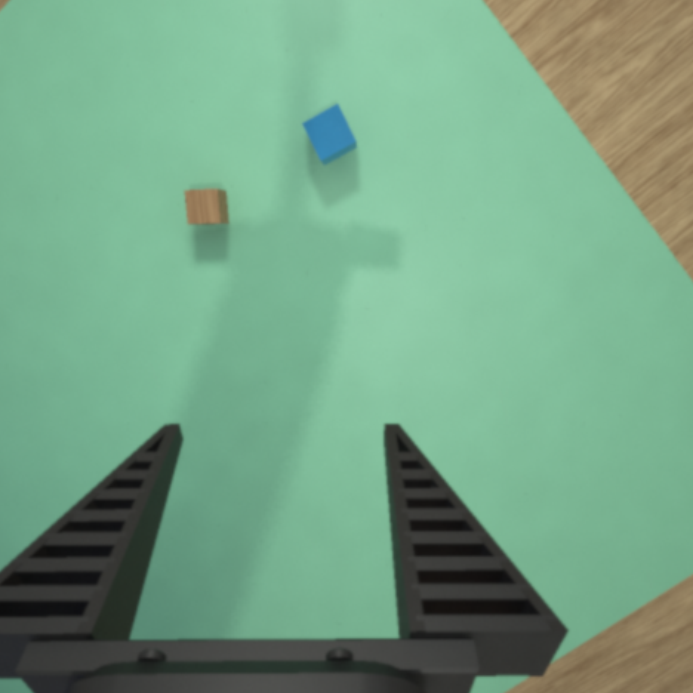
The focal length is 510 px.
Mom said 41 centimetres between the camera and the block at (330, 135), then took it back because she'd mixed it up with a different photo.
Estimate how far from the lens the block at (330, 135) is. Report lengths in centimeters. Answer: Approx. 36 centimetres
